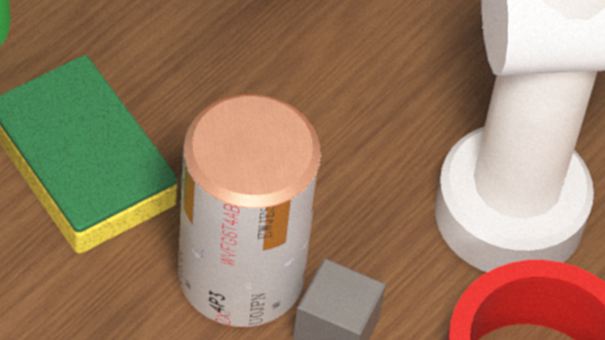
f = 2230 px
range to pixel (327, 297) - 112.9 cm.
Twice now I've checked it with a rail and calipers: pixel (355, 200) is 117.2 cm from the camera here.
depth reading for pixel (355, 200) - 117.2 cm.
